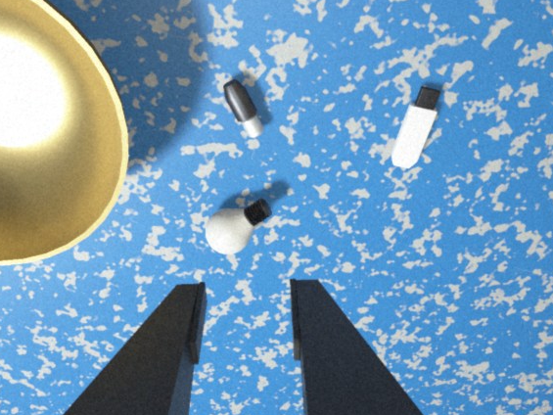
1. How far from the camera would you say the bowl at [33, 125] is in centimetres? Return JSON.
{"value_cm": 34.5}
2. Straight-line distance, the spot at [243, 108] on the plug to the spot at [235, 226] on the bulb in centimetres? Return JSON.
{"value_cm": 7.8}
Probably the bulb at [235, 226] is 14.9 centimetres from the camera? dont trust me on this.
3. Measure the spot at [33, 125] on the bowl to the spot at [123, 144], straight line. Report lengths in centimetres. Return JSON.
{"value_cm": 8.8}
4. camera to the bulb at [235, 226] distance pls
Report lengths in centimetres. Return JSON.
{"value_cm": 36.4}
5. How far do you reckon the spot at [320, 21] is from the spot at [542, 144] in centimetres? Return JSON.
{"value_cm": 17.1}
